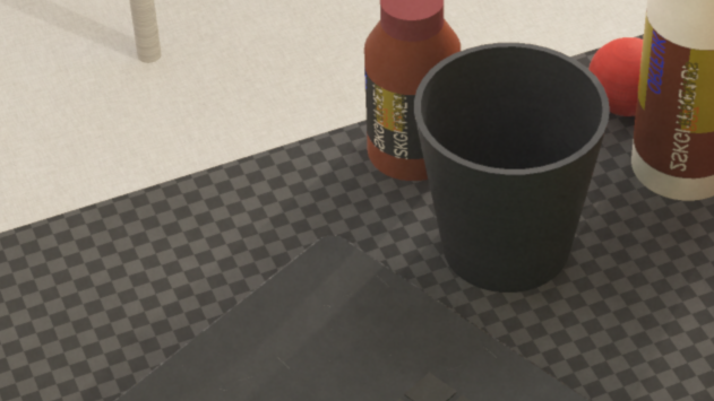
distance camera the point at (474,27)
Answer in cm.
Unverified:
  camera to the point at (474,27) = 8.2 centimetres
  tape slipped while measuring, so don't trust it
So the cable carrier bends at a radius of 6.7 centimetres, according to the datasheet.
about 222 centimetres
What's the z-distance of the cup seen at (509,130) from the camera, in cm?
about 88.1 centimetres
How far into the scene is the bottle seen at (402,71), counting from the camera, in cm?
about 87.3 centimetres
